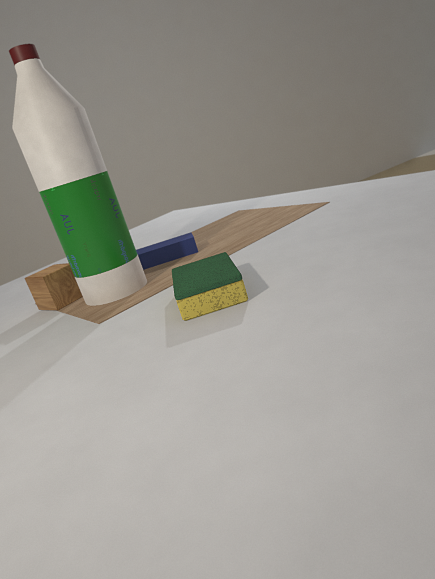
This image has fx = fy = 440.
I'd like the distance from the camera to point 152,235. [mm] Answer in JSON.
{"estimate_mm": 960}
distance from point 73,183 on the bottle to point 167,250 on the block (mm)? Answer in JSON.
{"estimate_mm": 194}
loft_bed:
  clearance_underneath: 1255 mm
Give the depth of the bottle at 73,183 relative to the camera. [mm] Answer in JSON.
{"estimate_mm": 519}
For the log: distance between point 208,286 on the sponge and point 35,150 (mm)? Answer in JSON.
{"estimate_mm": 267}
